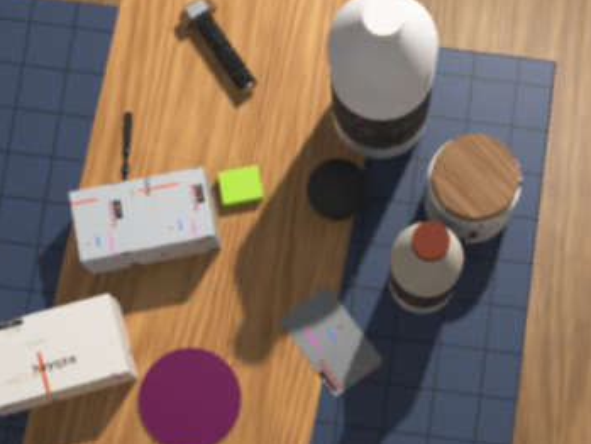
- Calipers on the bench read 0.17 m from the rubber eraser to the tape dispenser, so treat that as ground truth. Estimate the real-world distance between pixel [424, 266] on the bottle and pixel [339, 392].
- 0.22 m
